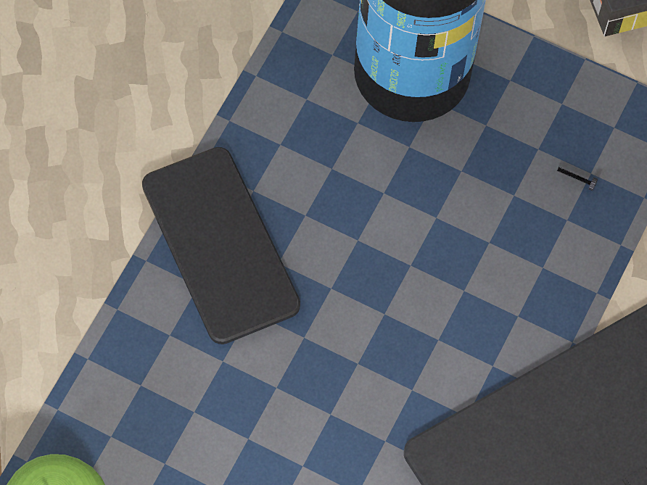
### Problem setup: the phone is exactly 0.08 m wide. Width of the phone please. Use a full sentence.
Measured across, the phone comes to 0.08 m.

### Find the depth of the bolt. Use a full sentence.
The bolt sits 1.8 m from the camera.

